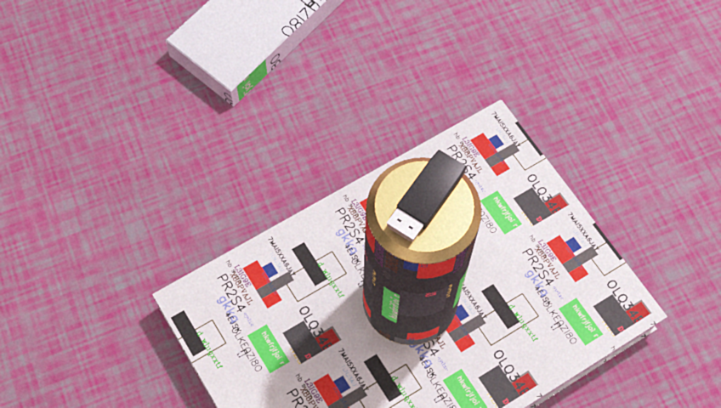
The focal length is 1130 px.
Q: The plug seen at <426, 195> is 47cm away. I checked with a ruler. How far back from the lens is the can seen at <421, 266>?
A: 47cm
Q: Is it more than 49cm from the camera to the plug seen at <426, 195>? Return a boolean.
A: False
